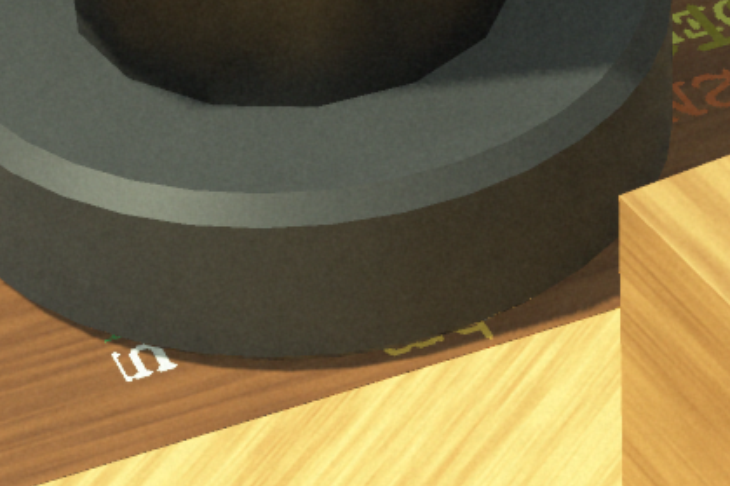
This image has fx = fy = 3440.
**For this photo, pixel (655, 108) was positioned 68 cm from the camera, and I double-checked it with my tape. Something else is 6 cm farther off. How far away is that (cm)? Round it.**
74 cm

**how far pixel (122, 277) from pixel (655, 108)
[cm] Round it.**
11 cm

